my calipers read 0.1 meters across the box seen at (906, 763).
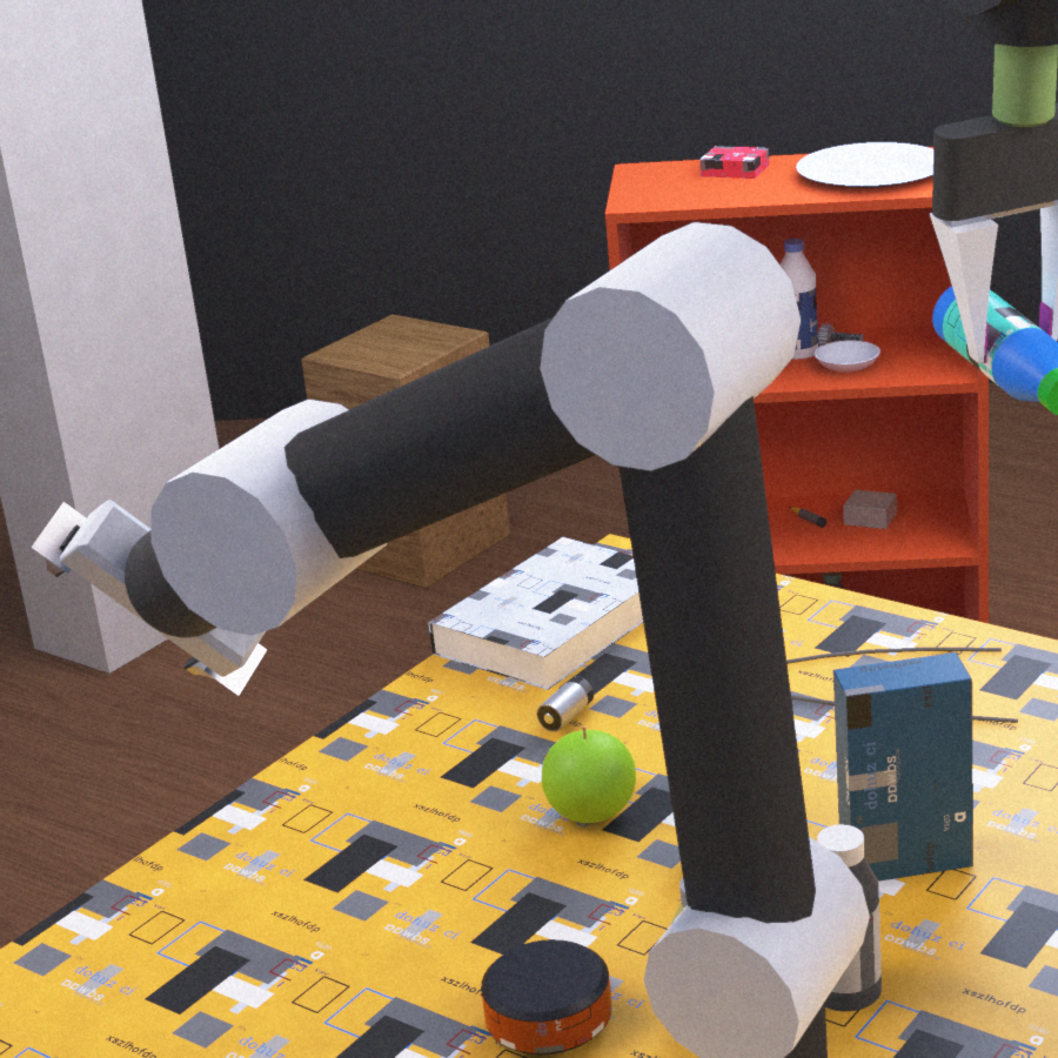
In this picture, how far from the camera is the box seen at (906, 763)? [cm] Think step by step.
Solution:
Actual size ≈ 10.0 cm (as stated)
Opposite edges: (838, 770), (973, 764)
Apparent size = √((973 - 838)² + (770 - 764)²) = 135 px
Focal length ≈ 2130 px
Depth = focal length × actual size / apparent size = 2130 × 10.0 / 135 = 157.8 cm
